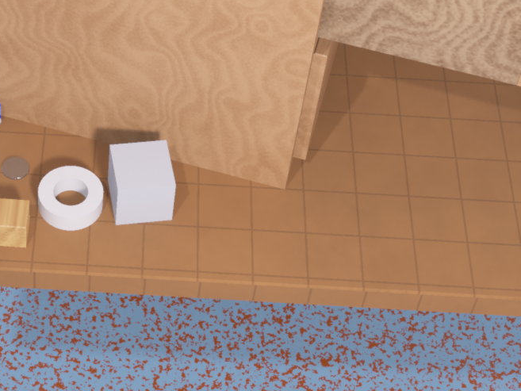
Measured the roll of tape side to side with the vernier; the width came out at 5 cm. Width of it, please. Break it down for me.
Real span = 5.0 cm (given)
No estimate is needed, so the answer is 5.0 cm.
